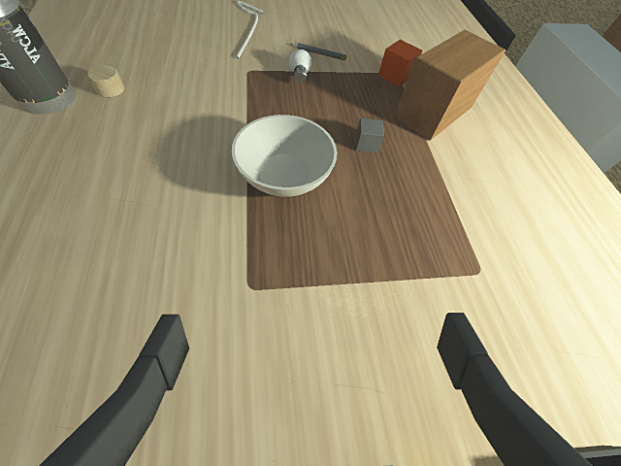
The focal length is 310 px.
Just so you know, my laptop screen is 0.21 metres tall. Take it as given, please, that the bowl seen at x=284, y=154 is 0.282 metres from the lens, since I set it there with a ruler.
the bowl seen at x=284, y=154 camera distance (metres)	0.282
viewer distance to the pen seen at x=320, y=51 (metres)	0.376
